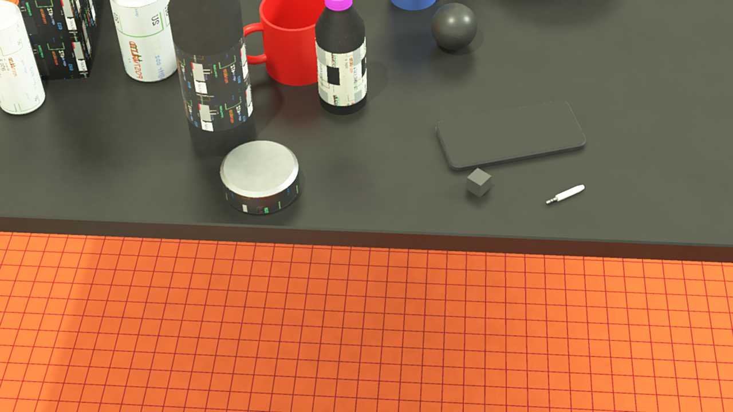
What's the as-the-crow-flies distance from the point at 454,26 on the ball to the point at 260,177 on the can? About 0.32 m
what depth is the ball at About 1.44 m
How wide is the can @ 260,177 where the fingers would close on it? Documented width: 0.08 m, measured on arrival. 0.08 m
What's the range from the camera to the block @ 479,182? About 1.26 m
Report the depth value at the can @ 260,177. About 1.25 m
